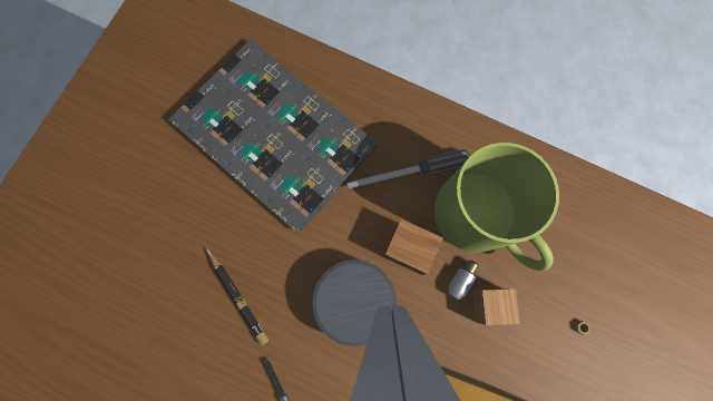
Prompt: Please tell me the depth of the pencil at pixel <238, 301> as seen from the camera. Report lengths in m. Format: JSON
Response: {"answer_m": 0.447}

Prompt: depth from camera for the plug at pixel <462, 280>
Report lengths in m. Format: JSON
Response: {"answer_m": 0.445}

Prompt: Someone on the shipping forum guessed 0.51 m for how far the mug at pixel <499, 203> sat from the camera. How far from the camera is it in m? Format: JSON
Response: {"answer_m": 0.478}

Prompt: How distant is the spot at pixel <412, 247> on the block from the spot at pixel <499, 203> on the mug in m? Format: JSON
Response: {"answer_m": 0.123}

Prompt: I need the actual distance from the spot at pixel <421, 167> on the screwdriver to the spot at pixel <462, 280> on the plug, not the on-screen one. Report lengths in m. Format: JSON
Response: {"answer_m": 0.129}

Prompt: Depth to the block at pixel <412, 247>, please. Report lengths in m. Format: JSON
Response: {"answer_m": 0.431}

